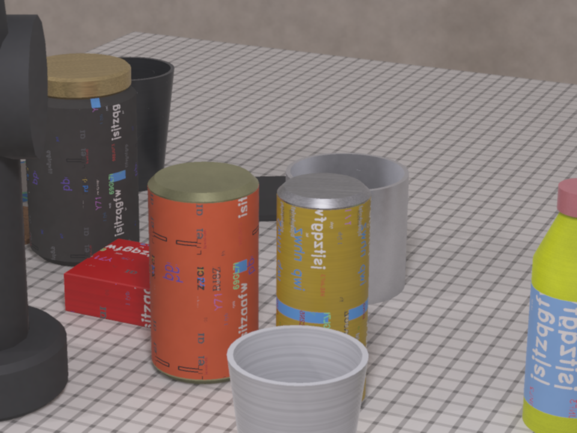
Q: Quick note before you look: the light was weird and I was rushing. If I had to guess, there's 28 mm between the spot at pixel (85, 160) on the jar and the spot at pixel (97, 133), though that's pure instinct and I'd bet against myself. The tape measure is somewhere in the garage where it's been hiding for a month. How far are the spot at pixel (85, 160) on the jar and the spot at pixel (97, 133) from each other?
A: 21 mm
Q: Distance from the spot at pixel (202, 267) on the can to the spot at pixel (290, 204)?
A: 81 mm
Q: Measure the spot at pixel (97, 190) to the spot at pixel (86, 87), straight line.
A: 74 mm
